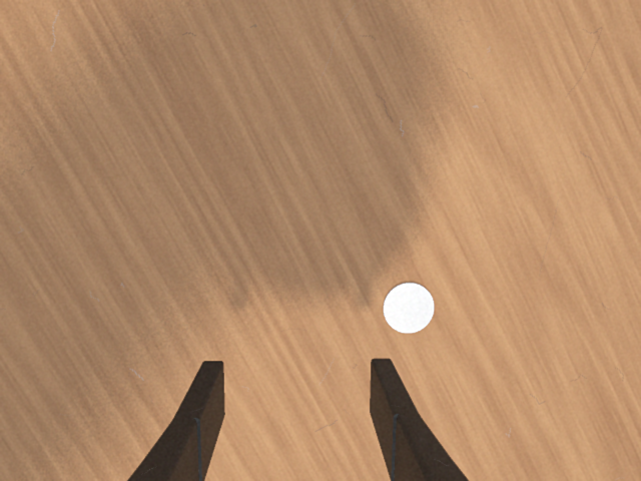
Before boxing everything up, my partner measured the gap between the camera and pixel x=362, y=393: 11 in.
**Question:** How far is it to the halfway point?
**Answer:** It works out to 5.5 in.

